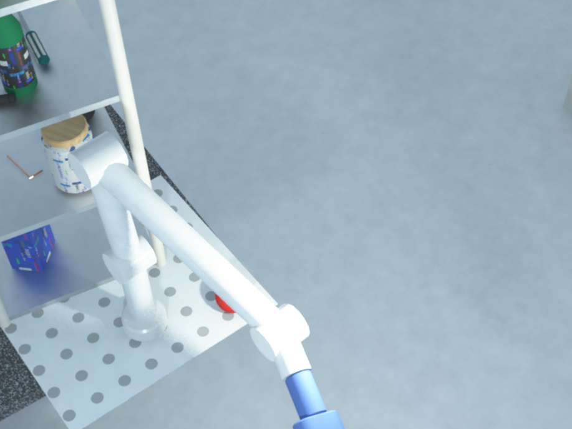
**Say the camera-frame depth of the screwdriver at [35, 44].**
149 centimetres

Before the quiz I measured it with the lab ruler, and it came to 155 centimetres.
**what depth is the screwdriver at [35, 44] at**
155 centimetres

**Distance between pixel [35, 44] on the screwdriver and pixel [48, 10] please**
11 centimetres

